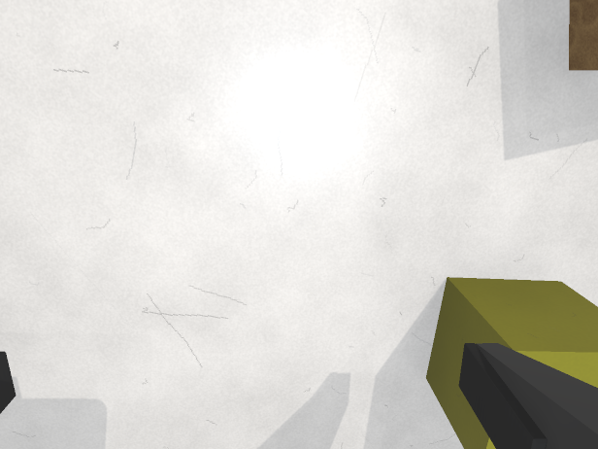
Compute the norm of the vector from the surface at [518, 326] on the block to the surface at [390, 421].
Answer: 6.8 cm
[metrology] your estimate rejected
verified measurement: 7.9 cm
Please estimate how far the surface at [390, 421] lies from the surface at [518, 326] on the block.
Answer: 7.9 cm
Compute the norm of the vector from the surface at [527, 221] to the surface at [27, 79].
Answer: 17.3 cm
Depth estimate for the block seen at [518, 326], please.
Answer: 13.5 cm
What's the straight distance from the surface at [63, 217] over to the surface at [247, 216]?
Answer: 6.1 cm
